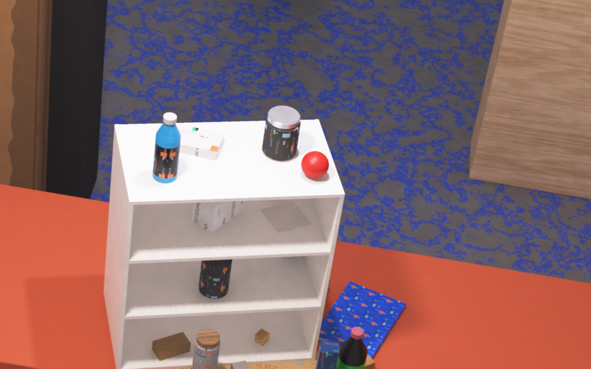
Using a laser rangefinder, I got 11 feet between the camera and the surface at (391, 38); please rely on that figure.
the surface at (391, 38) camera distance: 11 feet
